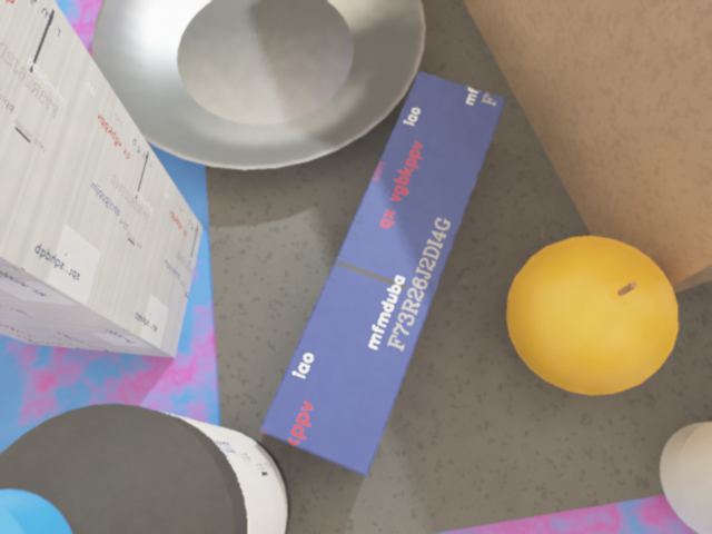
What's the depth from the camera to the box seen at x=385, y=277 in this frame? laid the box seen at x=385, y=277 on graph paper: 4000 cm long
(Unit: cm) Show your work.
4000 cm can't be right, so I'll go by the picture.
Physical span ≈ 18.2 cm
Edges: (313, 453), (469, 88)
Apparent span = sqrt((469 - 313)^2 + (453 - 88)^2) = 397 px
Focal length ≈ 540 px
Depth = focal length * physical span / apparent span = 540 * 18.2 / 397 = 24.8 cm
